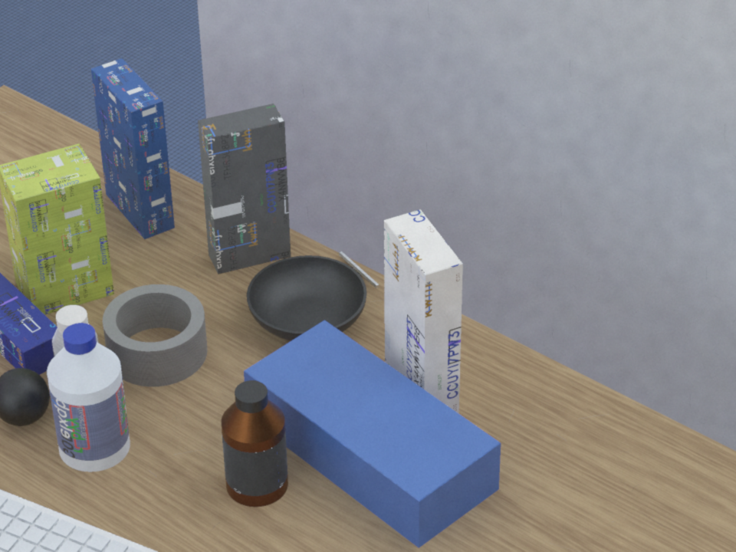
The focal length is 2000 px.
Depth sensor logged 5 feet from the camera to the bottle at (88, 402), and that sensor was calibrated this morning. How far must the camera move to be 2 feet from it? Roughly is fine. Going by the figure you gave, it's 3 feet.
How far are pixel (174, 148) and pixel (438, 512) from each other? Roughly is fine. Straight line: 5 feet.
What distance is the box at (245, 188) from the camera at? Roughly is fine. That's 6 feet.
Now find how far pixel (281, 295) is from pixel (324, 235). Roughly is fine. Straight line: 2 feet.
